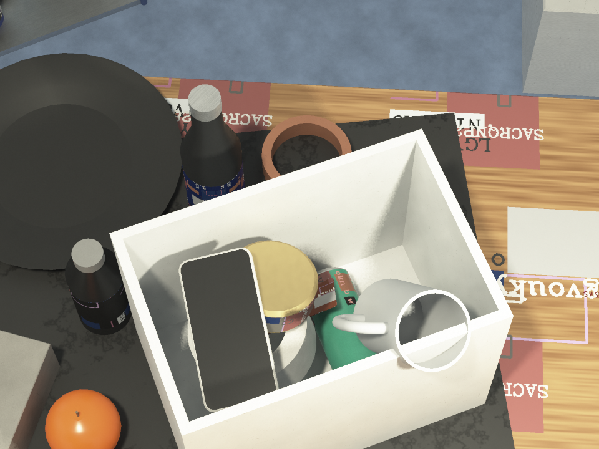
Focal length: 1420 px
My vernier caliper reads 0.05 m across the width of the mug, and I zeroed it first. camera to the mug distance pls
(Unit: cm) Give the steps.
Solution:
Real size ≈ 5.0 cm (as stated)
Endpoints: (393, 349), (419, 284)
Size in the image = sqrt((419 - 393)^2 + (349 - 284)^2) = 70 px
Distance from the camera = focal length * real size / size in the image = 1420 * 5.0 / 70 = 101.4 cm
